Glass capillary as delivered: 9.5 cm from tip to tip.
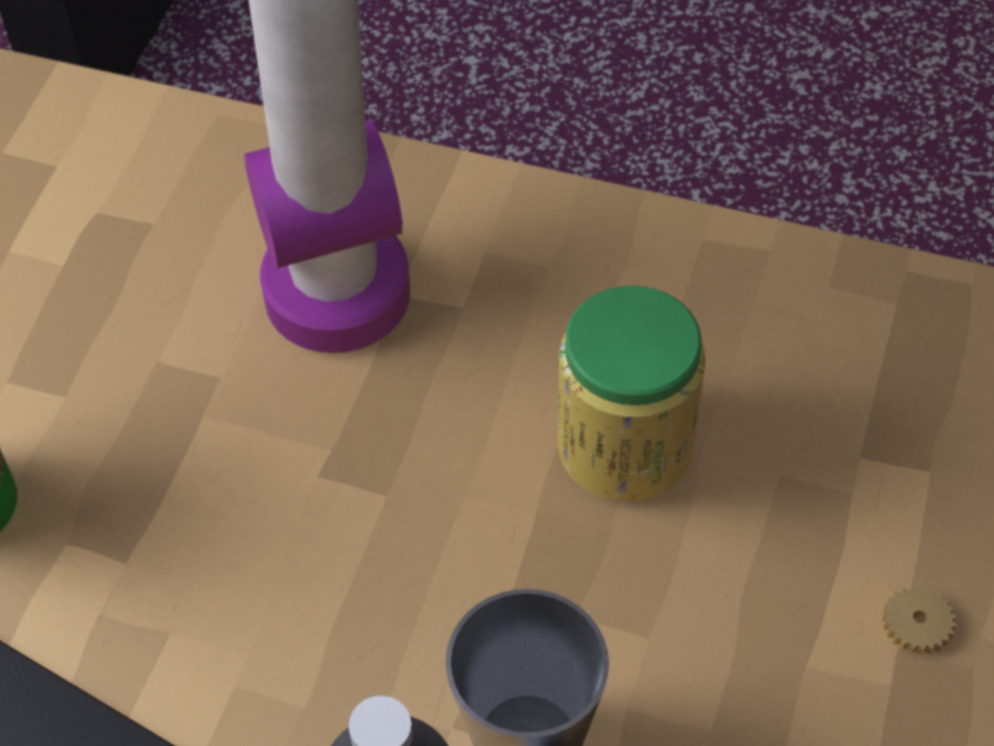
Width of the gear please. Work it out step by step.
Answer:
Depth ≈ 112.0 cm
Opposite edges: (882, 615), (955, 624)
Span in pixels = √((955 − 882)² + (624 − 615)²) = 74 px
Focal length ≈ 1820 px
Physical span = depth × span in pixels ÷ focal length = 112.0 × 74 ÷ 1820 = 4.6 cm
